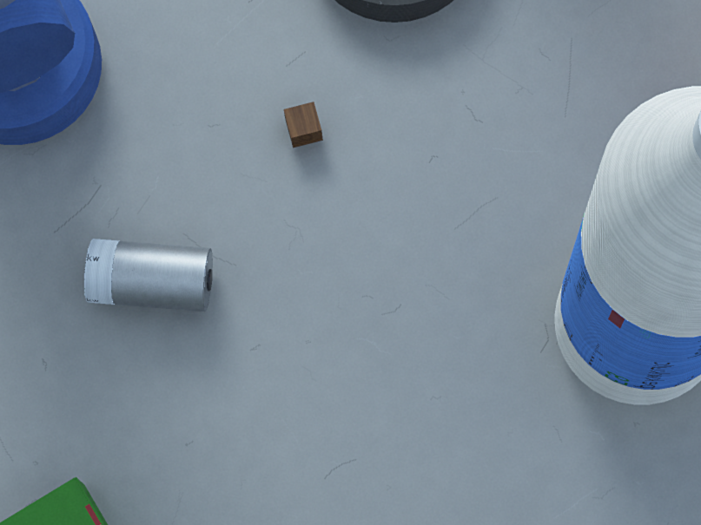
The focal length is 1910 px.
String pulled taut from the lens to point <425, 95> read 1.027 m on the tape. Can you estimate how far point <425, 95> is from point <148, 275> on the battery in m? Approx. 0.181 m.
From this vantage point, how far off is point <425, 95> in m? 1.027 m.
